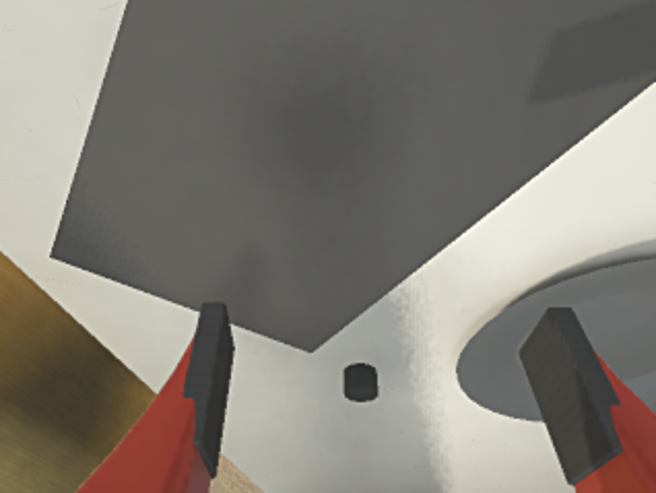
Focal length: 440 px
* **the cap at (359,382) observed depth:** 0.43 m.
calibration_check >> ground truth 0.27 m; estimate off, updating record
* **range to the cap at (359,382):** 0.27 m.
